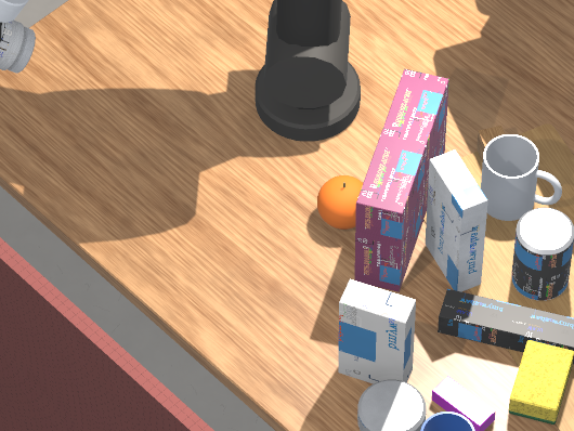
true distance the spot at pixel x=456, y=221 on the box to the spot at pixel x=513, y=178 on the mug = 0.14 metres
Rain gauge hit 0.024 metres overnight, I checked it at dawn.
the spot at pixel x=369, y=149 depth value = 3.68 metres
